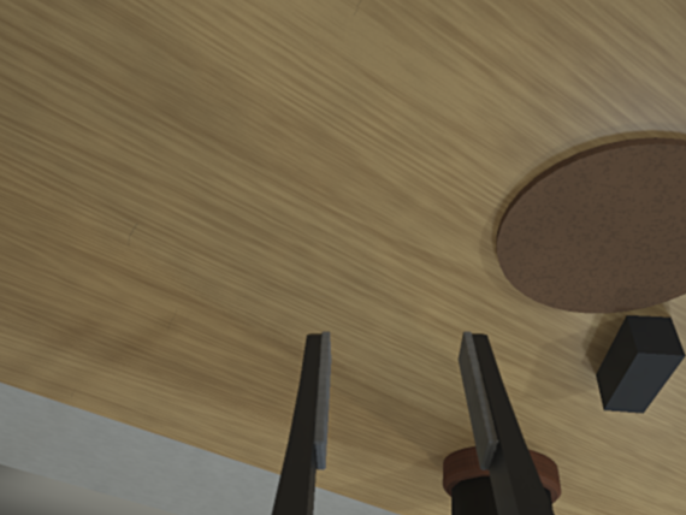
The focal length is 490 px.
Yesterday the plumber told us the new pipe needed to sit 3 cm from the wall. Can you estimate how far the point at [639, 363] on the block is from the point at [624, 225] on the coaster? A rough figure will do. 8 cm
